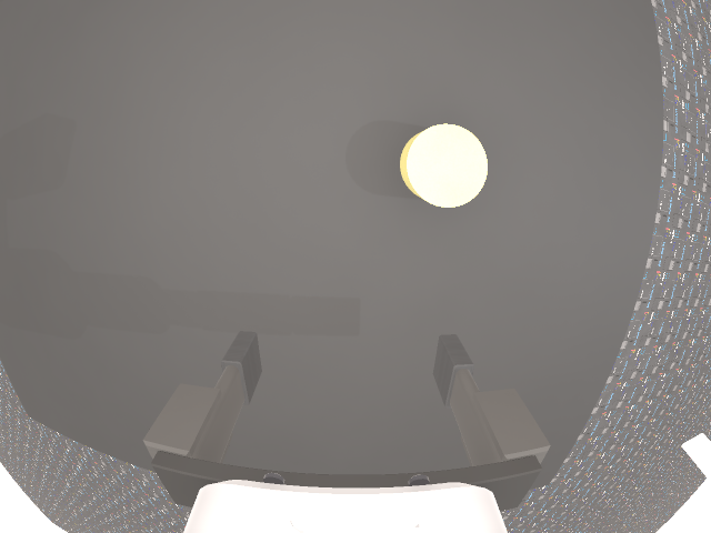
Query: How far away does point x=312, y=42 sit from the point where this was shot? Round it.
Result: 13cm
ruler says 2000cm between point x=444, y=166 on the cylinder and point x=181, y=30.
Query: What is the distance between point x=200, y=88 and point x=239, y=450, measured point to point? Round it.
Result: 25cm
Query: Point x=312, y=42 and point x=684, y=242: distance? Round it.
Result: 146cm
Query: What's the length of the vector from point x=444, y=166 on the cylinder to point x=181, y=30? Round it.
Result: That 2000cm doesn't fit this picture. I'd estimate 16cm.
